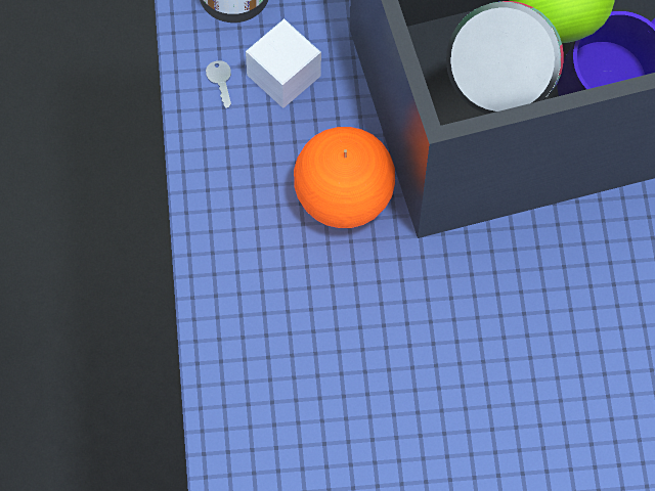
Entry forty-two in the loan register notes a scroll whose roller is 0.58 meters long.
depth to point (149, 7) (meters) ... 2.52
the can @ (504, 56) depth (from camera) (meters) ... 1.48
